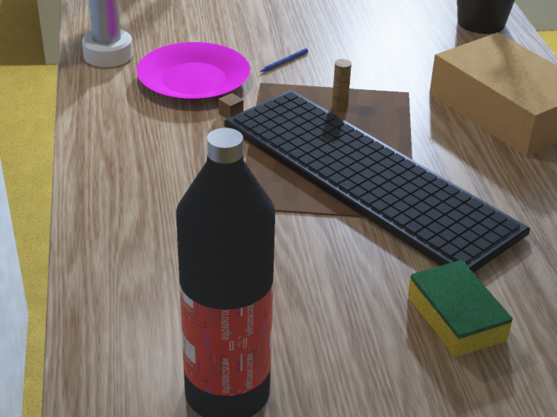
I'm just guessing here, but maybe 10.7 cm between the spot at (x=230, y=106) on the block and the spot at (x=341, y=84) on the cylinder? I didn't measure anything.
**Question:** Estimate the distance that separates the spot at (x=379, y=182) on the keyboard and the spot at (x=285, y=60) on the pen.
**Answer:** about 36.1 cm

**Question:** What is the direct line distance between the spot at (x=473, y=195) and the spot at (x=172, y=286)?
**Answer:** about 40.9 cm

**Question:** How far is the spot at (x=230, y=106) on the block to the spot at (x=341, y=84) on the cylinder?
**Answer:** about 16.3 cm

